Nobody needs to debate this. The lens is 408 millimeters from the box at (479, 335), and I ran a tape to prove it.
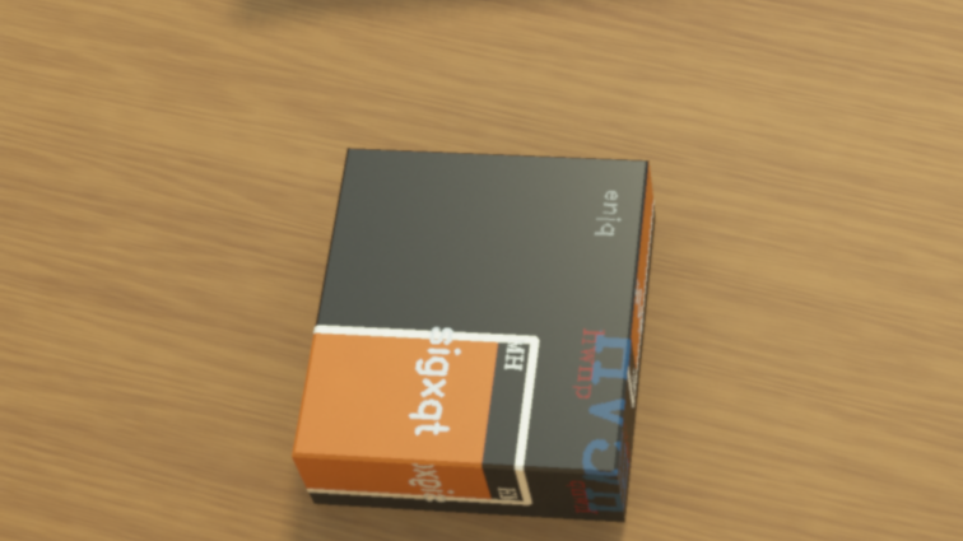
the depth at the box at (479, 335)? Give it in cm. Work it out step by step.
Distance from the camera = 40.8 cm (as stated)
Answer: 40.8 cm
